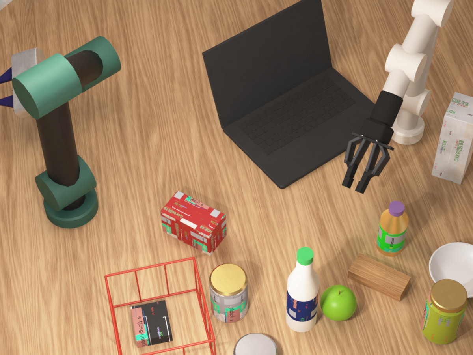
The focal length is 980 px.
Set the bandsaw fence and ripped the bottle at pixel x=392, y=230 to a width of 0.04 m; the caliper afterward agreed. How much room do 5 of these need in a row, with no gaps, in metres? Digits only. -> 0.2
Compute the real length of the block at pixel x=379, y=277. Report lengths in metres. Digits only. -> 0.09
